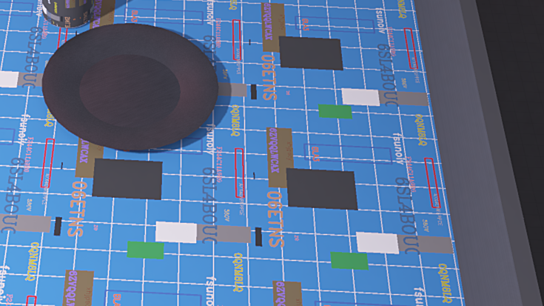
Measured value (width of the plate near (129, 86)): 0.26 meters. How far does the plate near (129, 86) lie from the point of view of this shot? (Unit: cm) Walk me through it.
Physical size ≈ 26.0 cm (as stated)
Edge pixels: (42, 86), (217, 86)
Size in pixels = 217 − 42 = 175 px
Focal length ≈ 1320 px
Distance from the camera = focal length × physical size ÷ size in pixels = 1320 × 26.0 ÷ 175 = 196.1 cm
